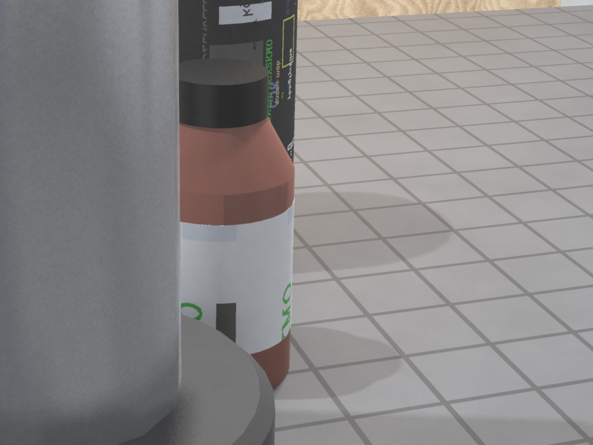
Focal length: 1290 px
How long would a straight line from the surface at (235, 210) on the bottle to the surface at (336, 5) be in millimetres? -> It's about 701 millimeters.
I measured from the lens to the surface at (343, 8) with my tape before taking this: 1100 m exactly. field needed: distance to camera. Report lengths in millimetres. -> It looks closer to 1058 millimeters, so I'd double-check that 1100 m.
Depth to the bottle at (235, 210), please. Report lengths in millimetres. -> Around 378 millimeters.
